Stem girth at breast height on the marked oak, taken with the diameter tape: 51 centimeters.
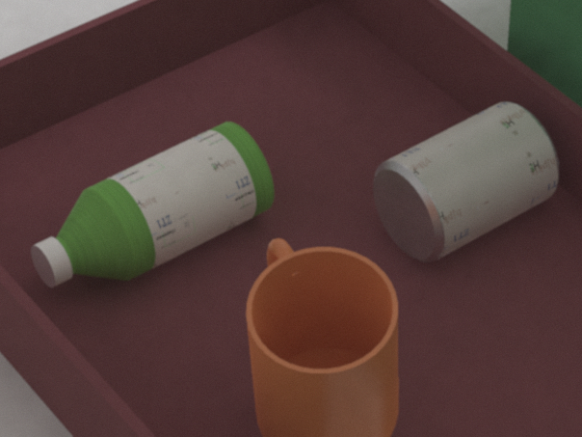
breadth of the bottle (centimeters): 7
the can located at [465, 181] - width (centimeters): 7
